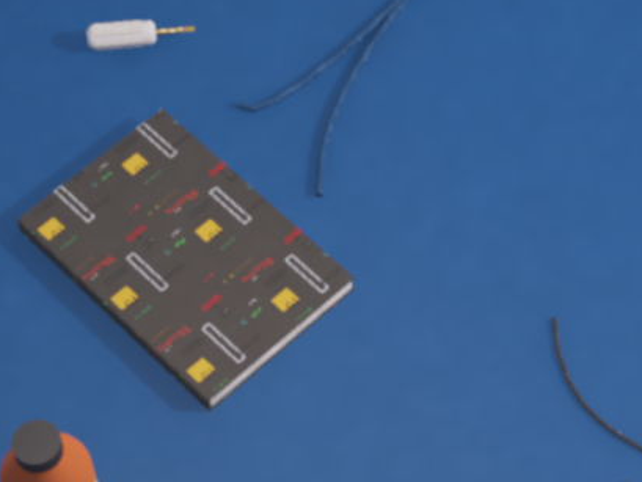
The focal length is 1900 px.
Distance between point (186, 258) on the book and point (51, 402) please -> 14.2 cm
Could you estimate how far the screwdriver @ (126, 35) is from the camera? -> 146.5 cm
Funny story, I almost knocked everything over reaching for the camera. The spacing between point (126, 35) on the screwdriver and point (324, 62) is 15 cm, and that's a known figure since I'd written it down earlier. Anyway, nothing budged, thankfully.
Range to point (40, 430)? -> 111.9 cm
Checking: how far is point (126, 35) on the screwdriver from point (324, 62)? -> 15 cm
